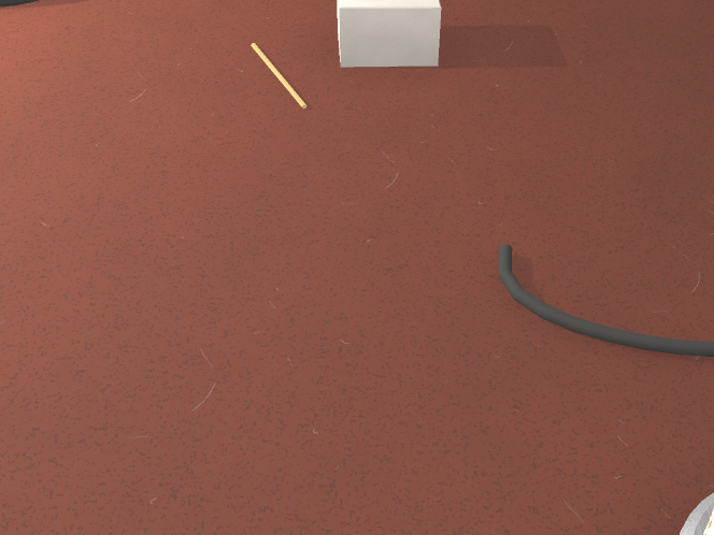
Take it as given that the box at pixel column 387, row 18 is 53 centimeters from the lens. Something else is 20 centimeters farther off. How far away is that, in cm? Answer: 73
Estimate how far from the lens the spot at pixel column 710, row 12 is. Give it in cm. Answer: 60.6
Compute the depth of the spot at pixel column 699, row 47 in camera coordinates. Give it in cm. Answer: 57.2
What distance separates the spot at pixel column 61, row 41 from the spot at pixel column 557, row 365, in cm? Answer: 35.7
